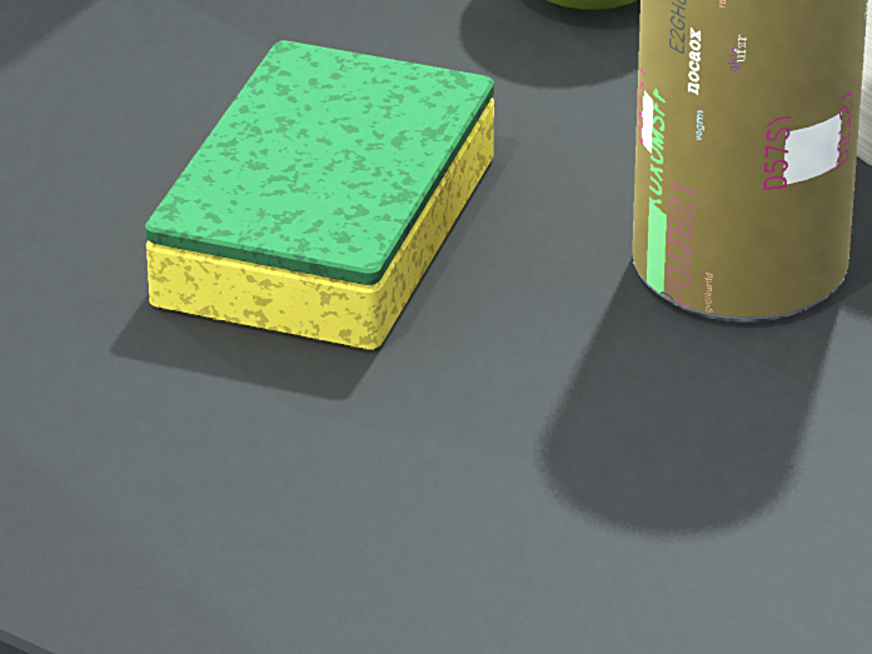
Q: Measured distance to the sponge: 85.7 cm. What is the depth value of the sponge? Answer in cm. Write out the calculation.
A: Distance = 85.7 cm (your figure)
Answer: 85.7 cm
